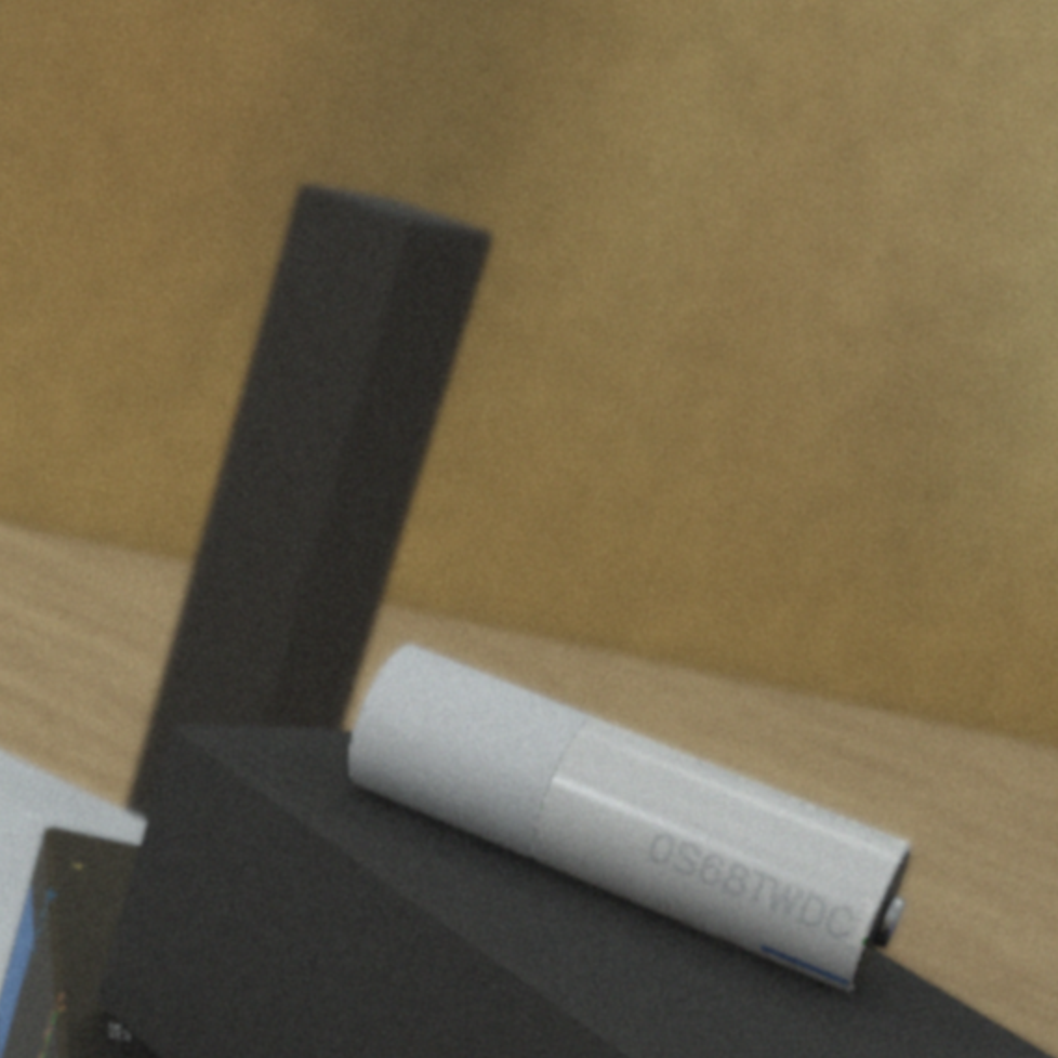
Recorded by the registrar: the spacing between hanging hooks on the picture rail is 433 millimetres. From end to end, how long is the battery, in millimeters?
Around 51 millimetres long.

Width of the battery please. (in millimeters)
14 millimetres wide.

